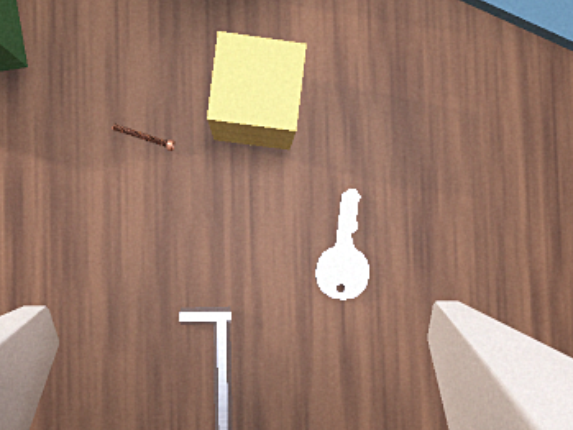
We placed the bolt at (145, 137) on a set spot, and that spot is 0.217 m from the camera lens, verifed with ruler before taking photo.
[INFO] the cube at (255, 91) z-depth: 0.191 m.
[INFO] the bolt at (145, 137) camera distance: 0.217 m.
